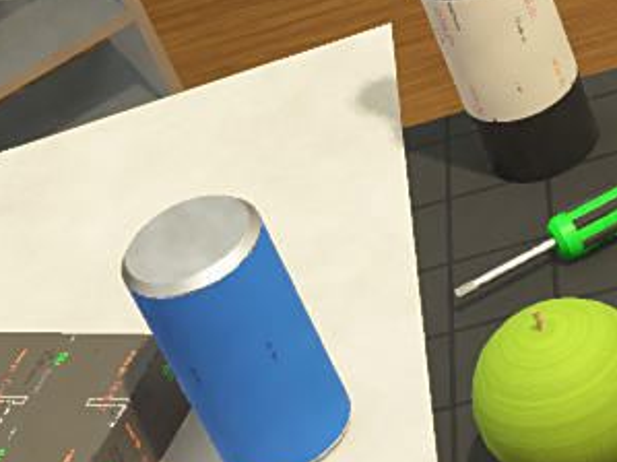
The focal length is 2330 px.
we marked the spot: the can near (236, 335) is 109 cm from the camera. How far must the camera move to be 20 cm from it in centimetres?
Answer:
89 cm.
